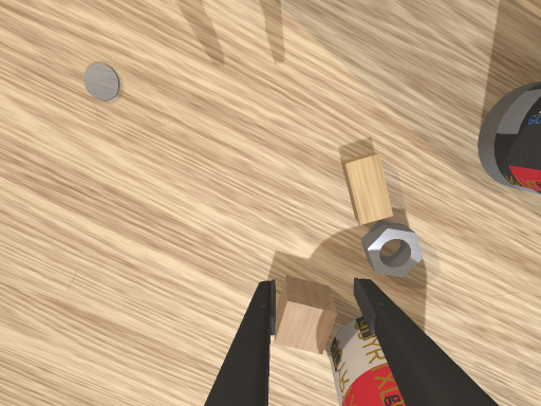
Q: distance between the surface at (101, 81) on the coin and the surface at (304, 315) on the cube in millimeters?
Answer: 197
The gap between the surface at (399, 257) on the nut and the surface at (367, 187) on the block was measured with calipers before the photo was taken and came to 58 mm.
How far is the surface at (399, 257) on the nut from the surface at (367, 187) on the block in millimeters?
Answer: 58
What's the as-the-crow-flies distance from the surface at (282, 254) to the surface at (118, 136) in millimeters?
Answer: 140
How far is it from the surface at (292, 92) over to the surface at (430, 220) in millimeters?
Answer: 130
